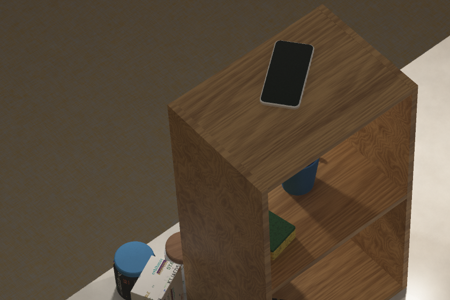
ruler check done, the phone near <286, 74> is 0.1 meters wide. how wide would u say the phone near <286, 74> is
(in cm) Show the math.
Physical span = 10.0 cm (given)
Answer: 10.0 cm
